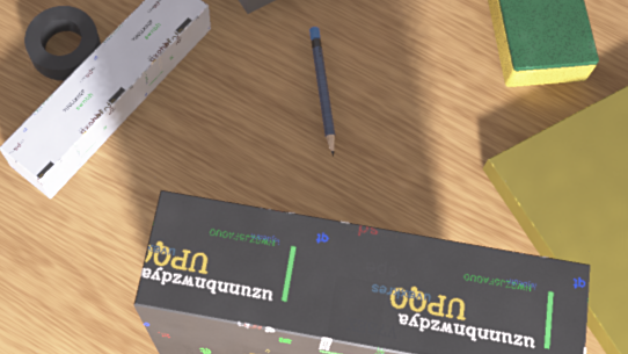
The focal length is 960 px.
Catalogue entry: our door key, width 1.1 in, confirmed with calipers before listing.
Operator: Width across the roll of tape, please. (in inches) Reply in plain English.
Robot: Measured across, the roll of tape comes to 2.3 in.
